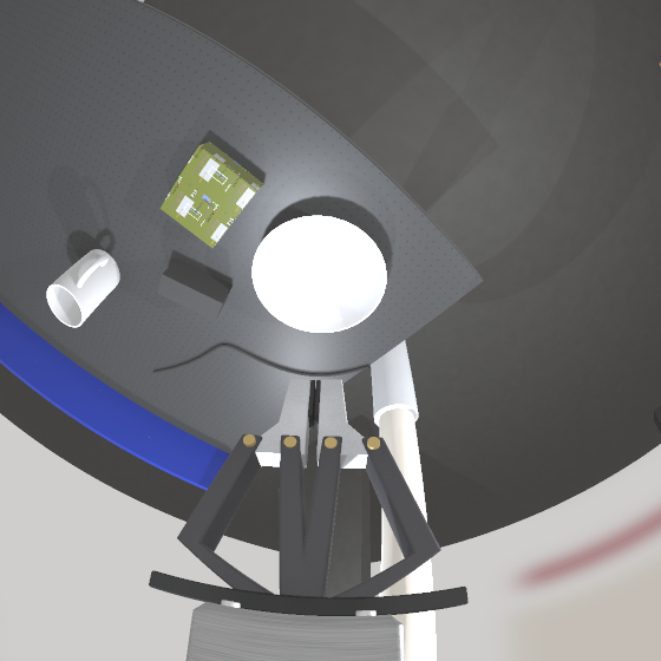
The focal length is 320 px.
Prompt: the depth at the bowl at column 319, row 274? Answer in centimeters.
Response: The depth is 43.6cm.

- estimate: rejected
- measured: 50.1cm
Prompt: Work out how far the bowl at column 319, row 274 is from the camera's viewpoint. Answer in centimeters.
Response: From what you told me, 50.1cm.

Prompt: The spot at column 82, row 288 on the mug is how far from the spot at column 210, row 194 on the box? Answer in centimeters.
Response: I get 27.4cm.

